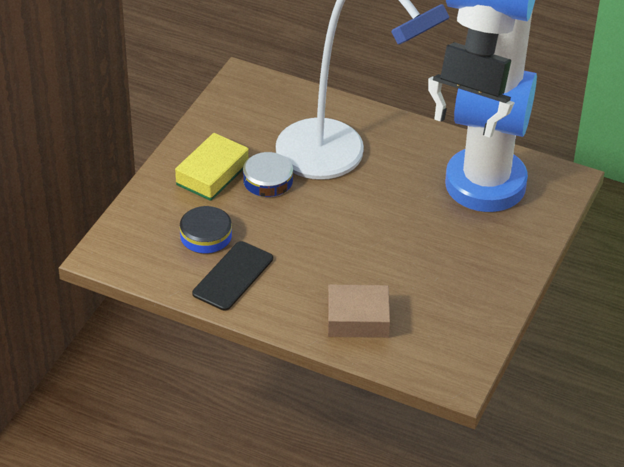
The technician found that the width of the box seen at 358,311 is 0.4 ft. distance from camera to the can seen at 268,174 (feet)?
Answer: approx. 12.2 ft
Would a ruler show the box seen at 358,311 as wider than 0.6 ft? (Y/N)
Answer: N
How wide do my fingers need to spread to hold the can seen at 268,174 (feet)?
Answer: approx. 0.3 ft
